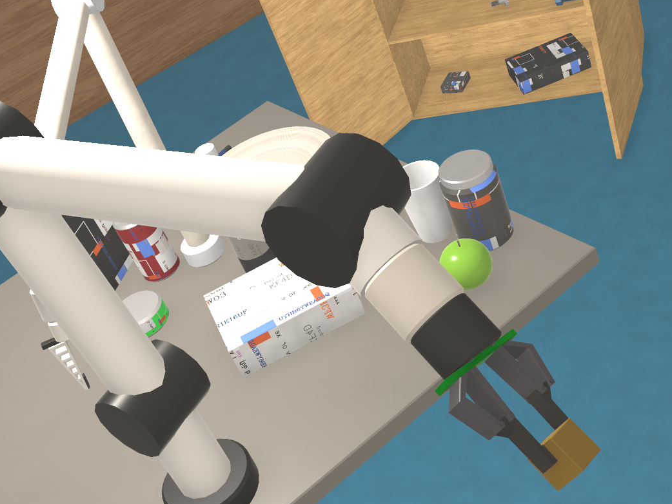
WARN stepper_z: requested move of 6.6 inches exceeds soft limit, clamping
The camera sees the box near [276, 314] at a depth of 55.6 inches.
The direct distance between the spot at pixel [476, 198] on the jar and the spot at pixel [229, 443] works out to 18.3 inches.
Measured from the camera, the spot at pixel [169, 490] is 49.4 inches away.
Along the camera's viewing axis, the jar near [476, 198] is 54.6 inches out.
